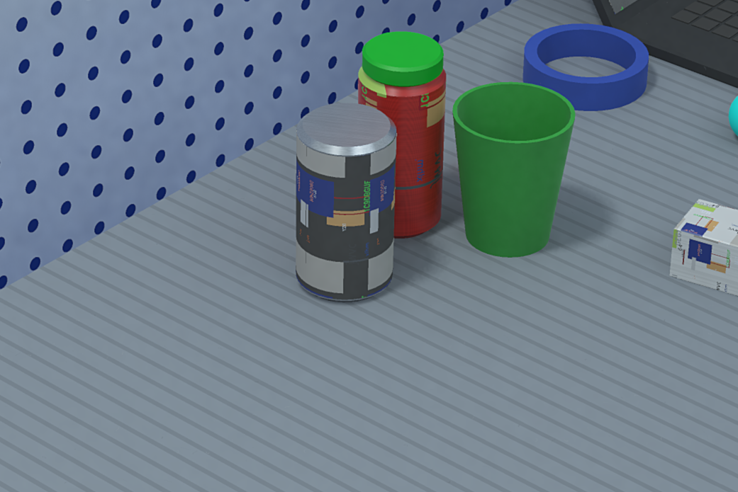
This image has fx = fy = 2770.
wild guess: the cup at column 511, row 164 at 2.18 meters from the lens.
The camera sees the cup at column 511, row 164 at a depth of 1.87 meters.
